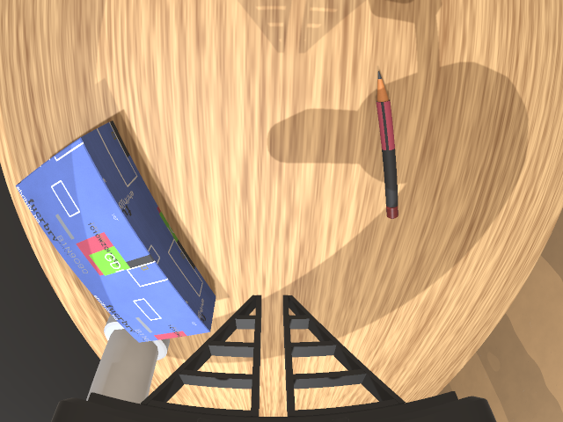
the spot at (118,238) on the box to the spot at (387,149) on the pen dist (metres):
0.217
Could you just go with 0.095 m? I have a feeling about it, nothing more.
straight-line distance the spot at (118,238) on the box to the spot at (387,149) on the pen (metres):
0.217
